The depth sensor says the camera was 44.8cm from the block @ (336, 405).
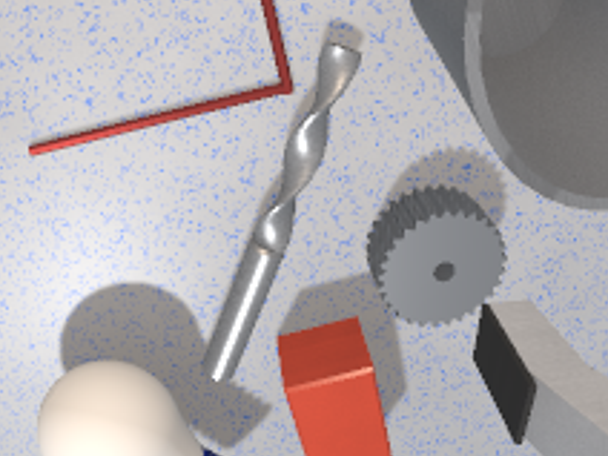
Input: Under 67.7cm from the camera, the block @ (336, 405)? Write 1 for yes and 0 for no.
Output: 1
